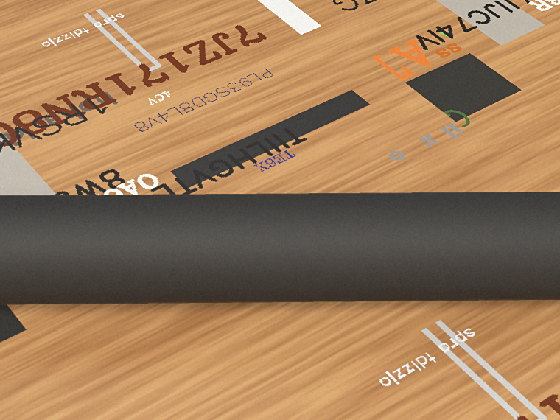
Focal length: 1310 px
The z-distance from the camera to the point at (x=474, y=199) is 29.4 centimetres.
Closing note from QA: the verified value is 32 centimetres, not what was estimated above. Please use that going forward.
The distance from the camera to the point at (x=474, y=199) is 32 centimetres.
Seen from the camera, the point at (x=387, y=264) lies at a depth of 31.3 centimetres.
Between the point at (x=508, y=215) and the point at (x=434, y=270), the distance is 2.2 centimetres.
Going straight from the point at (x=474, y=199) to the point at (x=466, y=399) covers 4.9 centimetres.
